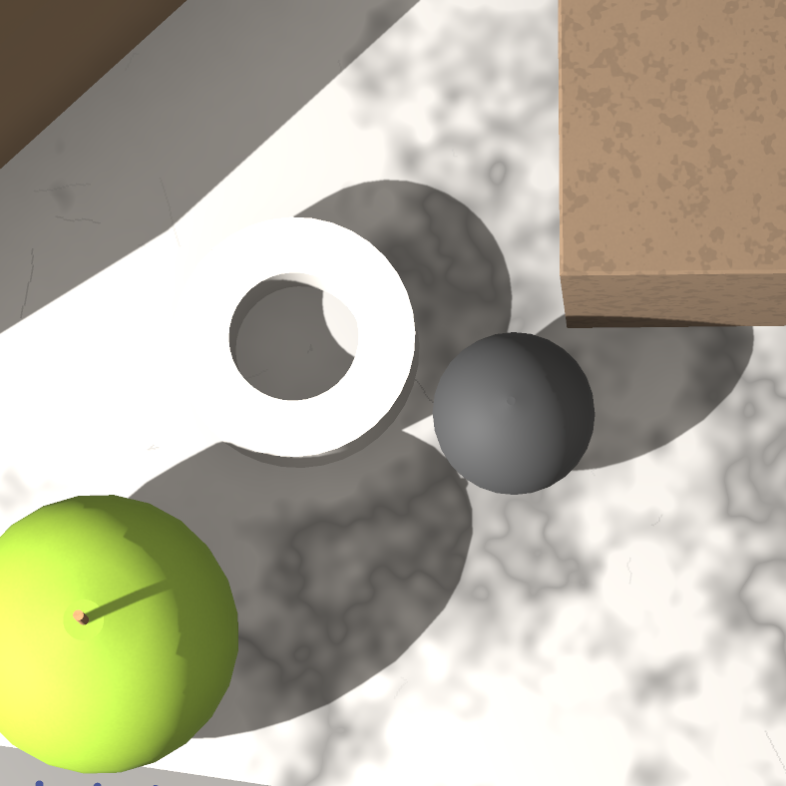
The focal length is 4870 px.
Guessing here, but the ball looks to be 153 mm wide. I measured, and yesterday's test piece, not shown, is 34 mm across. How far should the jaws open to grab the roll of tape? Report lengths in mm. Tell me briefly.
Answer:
About 60 mm.
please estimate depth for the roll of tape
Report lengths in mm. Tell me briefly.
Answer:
Roughly 1203 mm.
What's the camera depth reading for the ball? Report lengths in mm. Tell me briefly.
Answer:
The depth is 1176 mm.
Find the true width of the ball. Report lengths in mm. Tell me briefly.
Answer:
Somewhere near 39 mm.
